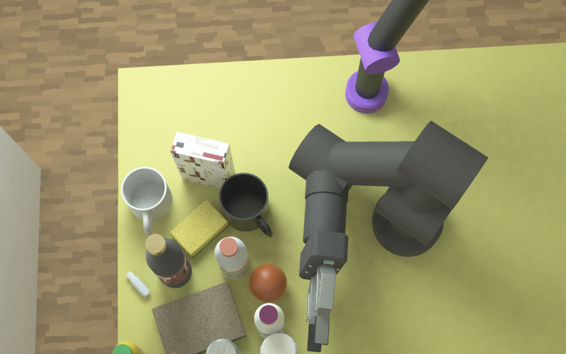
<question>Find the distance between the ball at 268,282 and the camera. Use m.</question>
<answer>The camera is 1.4 meters from the ball at 268,282.</answer>
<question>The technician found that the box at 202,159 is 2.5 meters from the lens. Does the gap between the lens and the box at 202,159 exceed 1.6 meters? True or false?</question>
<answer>true</answer>
